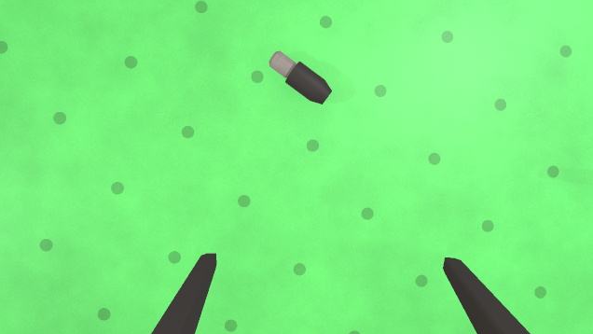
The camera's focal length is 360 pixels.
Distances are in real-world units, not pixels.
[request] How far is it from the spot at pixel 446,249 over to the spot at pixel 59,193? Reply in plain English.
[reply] A straight line from the spot at pixel 446,249 to the spot at pixel 59,193 would be 22.8 centimeters long.
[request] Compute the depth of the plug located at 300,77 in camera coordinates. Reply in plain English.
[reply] The camera sees the plug located at 300,77 at a depth of 19.8 centimeters.
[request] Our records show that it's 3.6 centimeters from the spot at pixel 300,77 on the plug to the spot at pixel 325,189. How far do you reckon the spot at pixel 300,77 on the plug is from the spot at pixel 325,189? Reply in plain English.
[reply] The distance from the spot at pixel 300,77 on the plug to the spot at pixel 325,189 is 3.6 centimeters.
